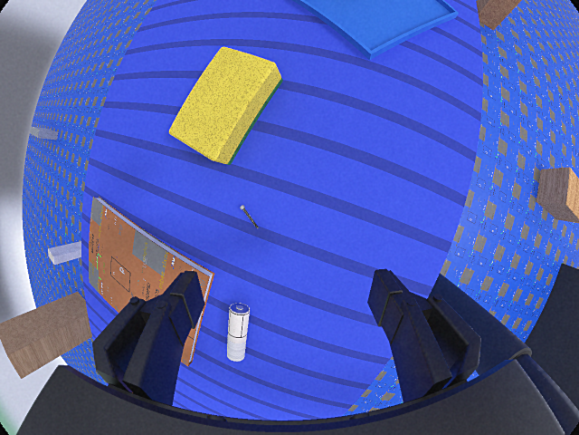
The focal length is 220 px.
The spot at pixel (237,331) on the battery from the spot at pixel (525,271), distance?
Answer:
150.6 centimetres
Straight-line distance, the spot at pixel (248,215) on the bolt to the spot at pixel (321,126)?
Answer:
10.6 centimetres
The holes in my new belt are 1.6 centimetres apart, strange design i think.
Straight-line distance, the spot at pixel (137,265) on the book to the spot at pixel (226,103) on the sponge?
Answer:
21.9 centimetres
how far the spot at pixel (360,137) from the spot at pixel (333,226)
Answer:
8.4 centimetres
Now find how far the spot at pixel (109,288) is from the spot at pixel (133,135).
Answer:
23.1 centimetres
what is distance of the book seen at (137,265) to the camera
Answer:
22.9 centimetres
